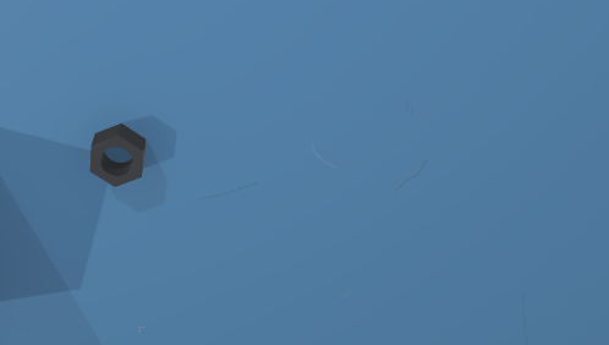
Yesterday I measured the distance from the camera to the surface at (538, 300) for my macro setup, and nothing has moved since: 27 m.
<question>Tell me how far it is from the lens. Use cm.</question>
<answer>I think there's been a mix-up: it looks like 27.3 cm, not 27 m.</answer>
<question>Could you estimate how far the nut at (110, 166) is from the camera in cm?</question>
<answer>22.2 cm</answer>
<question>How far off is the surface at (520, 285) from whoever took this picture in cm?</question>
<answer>26.8 cm</answer>
